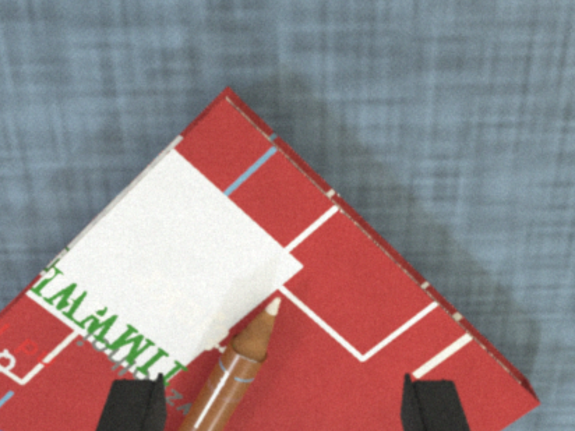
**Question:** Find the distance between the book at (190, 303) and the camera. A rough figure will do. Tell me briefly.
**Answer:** Its depth is about 0.17 m.

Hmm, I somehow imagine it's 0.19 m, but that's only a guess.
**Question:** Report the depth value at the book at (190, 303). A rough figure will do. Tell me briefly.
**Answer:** Maybe 0.17 m.

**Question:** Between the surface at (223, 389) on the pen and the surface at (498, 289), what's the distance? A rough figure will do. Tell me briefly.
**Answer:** It comes to 0.08 m.

